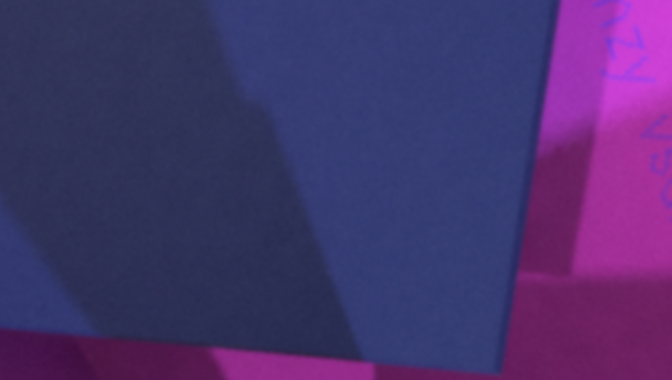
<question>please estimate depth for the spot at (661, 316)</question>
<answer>Around 12 centimeters.</answer>
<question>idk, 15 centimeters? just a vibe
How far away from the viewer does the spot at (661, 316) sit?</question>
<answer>Around 12 centimeters.</answer>
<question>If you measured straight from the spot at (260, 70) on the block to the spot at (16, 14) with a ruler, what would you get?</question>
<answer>Around 1.9 centimeters.</answer>
